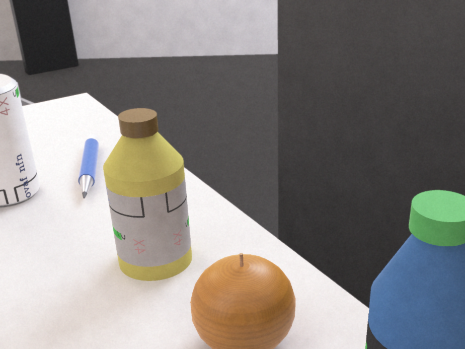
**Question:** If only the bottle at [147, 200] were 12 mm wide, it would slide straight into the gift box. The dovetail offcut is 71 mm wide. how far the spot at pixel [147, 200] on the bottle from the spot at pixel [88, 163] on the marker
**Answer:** Approx. 229 mm

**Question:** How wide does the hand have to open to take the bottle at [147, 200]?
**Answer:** Approx. 63 mm

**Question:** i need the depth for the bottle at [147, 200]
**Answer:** Approx. 499 mm

